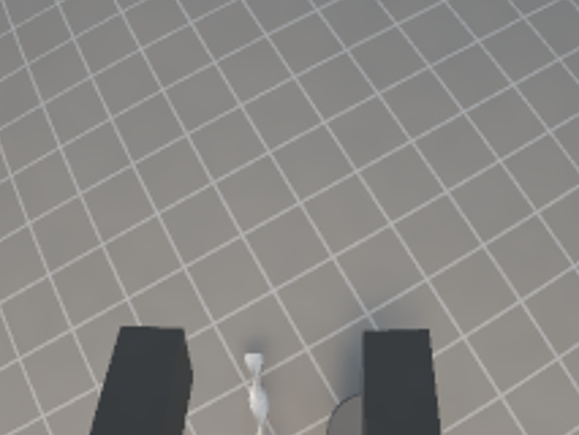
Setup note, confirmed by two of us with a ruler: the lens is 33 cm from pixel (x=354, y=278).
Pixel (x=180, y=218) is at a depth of 35 cm.
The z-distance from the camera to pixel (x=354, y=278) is 33 cm.
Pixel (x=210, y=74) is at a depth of 38 cm.
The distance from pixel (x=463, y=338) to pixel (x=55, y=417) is 19 cm.
